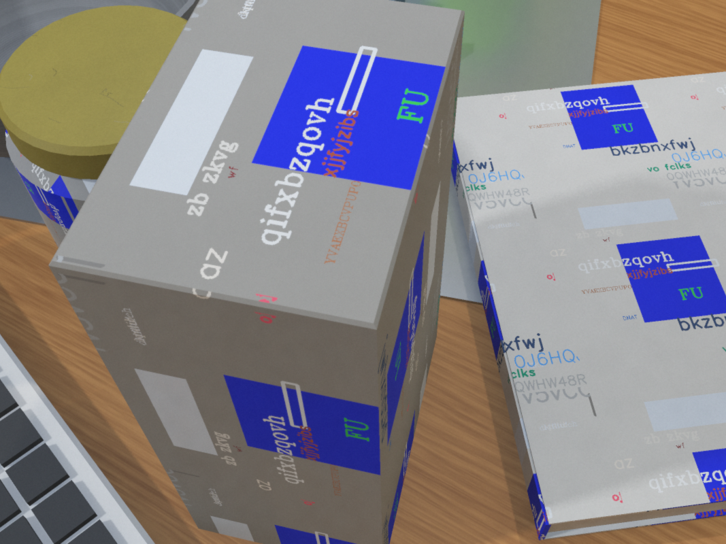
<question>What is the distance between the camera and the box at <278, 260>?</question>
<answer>17.1 cm.</answer>
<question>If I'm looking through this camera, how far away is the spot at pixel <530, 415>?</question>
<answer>It's about 30.8 cm away.</answer>
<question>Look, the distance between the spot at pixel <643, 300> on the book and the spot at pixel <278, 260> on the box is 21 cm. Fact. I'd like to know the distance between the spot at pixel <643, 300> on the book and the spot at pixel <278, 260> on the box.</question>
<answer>21 cm</answer>
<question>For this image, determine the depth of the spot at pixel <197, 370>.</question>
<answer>Depth: 19.6 cm.</answer>
